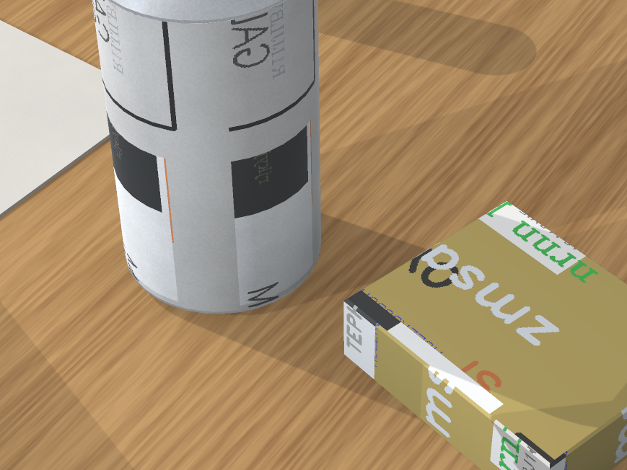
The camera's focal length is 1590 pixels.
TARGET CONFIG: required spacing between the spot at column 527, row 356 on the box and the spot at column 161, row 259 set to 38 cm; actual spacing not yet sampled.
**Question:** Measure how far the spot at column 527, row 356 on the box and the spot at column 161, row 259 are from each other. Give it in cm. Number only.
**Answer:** 11.9

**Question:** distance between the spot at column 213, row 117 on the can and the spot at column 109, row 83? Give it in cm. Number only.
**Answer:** 3.6

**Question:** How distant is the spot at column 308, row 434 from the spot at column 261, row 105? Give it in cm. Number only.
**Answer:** 10

